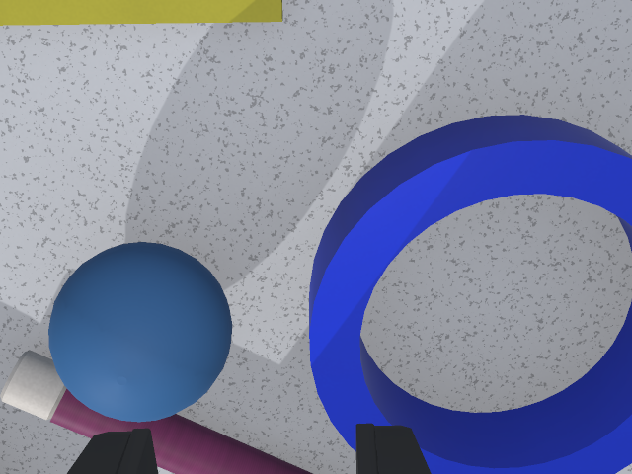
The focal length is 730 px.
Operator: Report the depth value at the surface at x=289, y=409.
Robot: It's roughly 211 mm from the lens.
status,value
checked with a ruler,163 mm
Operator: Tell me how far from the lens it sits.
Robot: 163 mm.
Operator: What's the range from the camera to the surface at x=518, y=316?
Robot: That's 154 mm.
